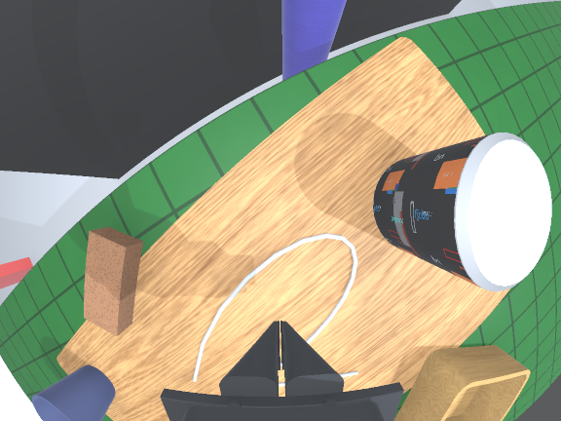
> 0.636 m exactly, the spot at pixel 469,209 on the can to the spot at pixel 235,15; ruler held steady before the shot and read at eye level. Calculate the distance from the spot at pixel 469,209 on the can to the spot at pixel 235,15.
0.636 m.
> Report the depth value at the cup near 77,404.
Approximately 0.143 m.
